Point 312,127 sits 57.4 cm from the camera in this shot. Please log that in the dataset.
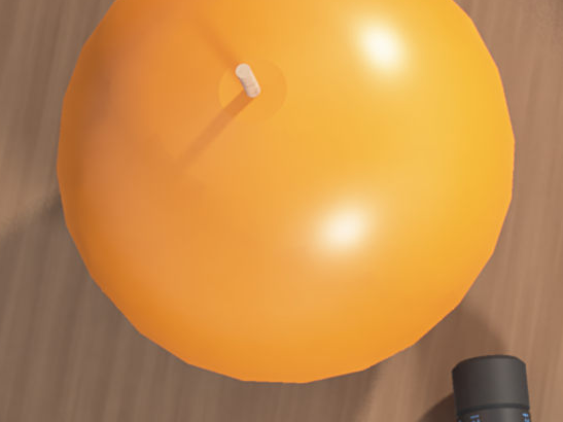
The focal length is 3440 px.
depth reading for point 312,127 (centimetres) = 57.4
